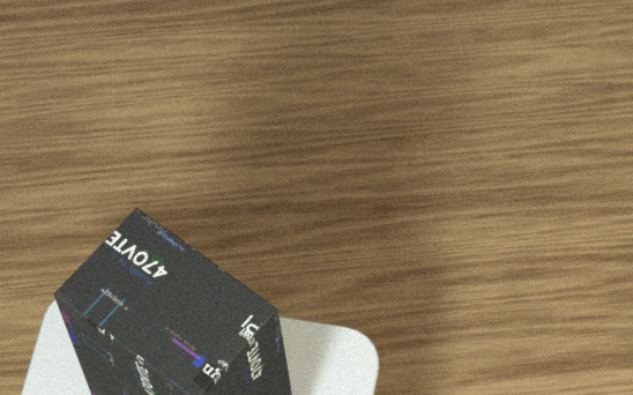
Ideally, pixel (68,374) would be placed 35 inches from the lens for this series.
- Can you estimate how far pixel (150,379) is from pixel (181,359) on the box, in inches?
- Around 1 inch.
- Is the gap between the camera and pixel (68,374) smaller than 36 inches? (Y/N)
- N.
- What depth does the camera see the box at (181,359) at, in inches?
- Around 39.9 inches.
